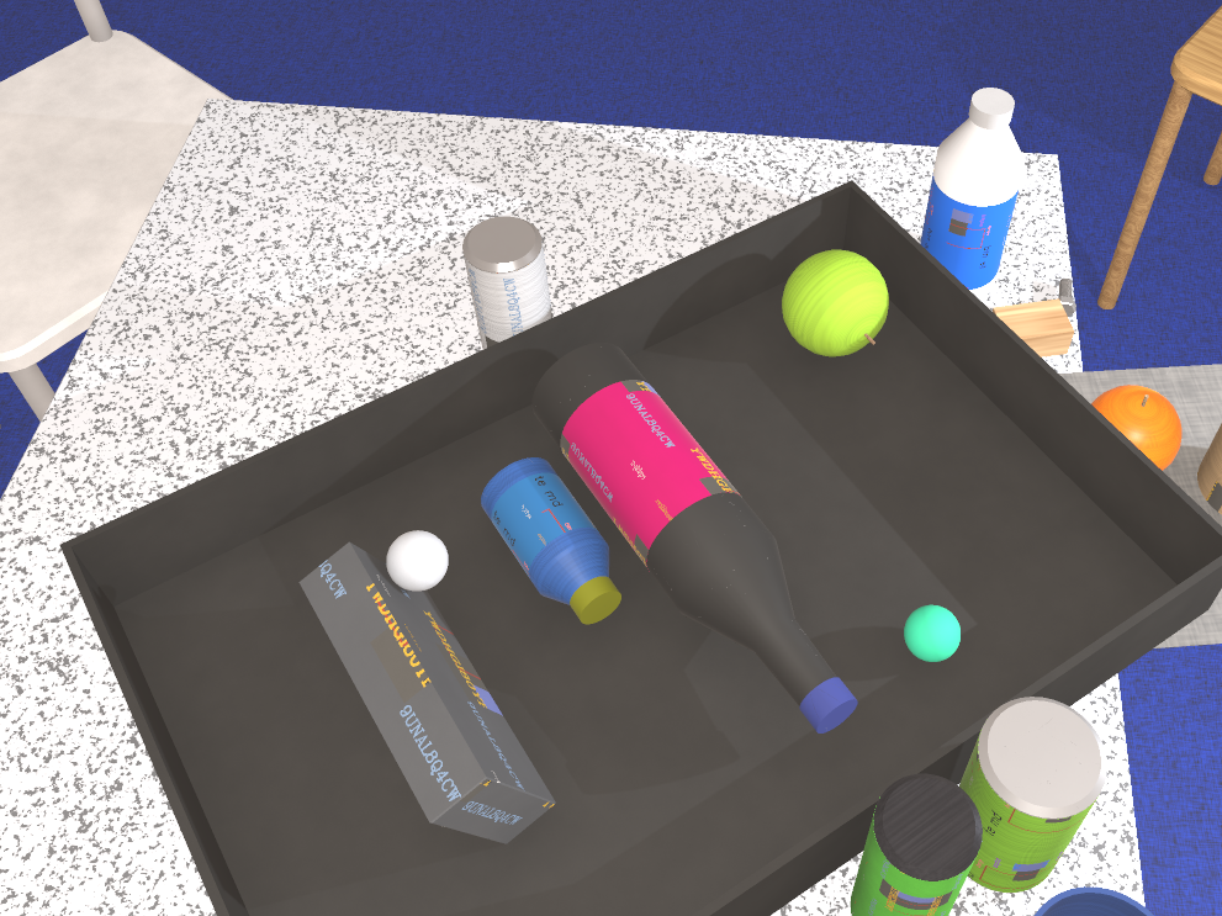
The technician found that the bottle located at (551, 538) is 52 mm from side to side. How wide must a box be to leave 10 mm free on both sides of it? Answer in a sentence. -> That would be 72 mm.
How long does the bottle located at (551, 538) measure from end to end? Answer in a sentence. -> The longest visible dimension of the bottle located at (551, 538) is 119 mm.
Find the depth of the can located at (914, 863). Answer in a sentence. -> In camera coordinates, the can located at (914, 863) has a depth of 618 mm.
